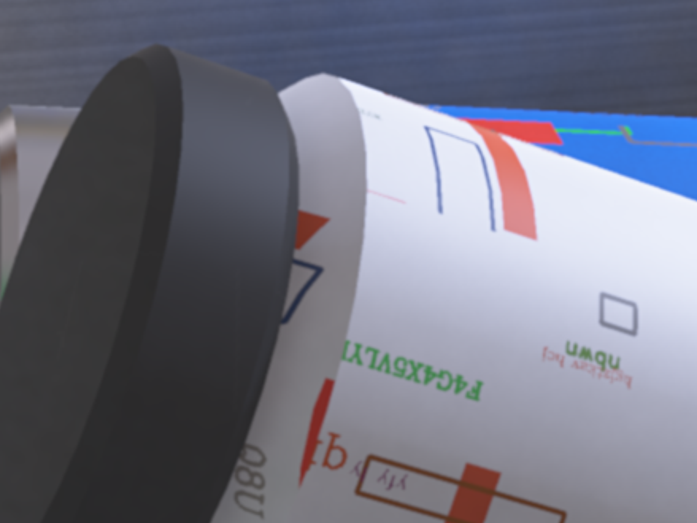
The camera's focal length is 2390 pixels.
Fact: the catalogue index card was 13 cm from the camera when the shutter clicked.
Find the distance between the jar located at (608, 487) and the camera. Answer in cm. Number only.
22.8
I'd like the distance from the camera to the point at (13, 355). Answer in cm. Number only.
25.5
